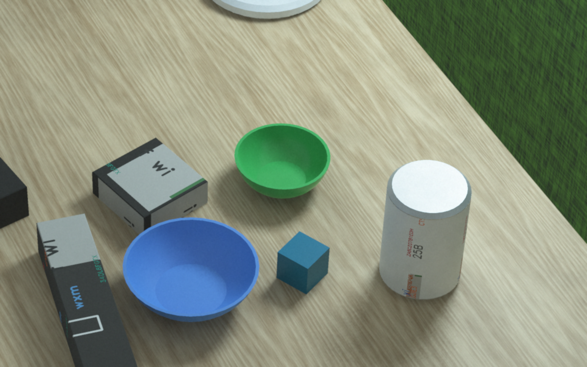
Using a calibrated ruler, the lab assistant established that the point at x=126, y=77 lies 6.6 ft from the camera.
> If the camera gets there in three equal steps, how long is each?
2.2 ft
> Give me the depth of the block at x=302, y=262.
5.9 ft
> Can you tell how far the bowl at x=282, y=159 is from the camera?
6.3 ft
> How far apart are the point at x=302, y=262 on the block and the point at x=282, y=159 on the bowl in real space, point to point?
0.5 ft
